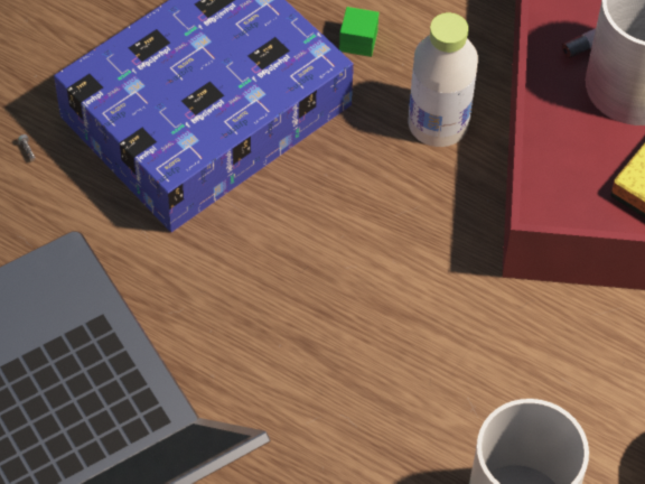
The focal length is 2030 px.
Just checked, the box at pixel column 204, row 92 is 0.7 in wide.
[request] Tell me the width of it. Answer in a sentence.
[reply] It looks closer to 0.7 feet, so I'd double-check that 0.7 in.
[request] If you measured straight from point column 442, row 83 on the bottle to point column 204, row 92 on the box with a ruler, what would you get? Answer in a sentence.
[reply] It's about 0.6 feet.
